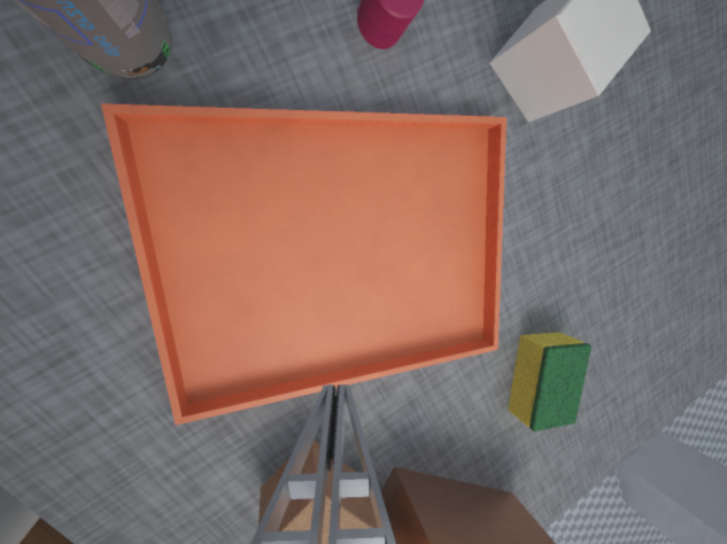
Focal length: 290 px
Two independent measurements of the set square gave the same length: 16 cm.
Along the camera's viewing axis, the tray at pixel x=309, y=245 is 21.6 cm out.
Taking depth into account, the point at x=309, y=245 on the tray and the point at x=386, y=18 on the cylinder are 15.3 cm apart.
